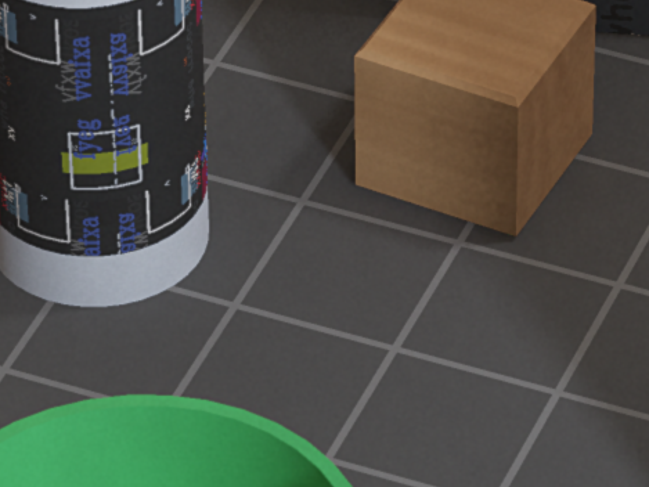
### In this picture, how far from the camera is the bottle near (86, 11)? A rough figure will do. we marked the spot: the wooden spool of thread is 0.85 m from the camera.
roughly 1.15 m

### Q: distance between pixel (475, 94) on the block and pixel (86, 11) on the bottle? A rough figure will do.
roughly 0.1 m

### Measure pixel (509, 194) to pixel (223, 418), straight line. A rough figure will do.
roughly 0.21 m

